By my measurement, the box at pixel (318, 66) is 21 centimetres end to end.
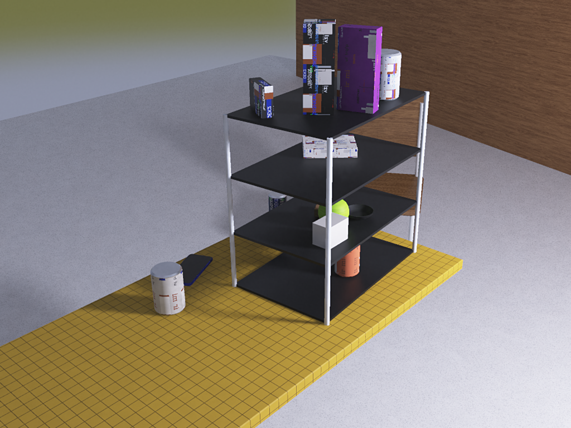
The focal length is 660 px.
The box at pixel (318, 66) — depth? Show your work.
True size = 21.0 cm, as given
Edge pixels: (319, 19), (319, 114)
Size in pixels = 114 - 19 = 95 px
Depth = focal length * true size / size in pixels = 660 * 21.0 / 95 = 145.9 cm
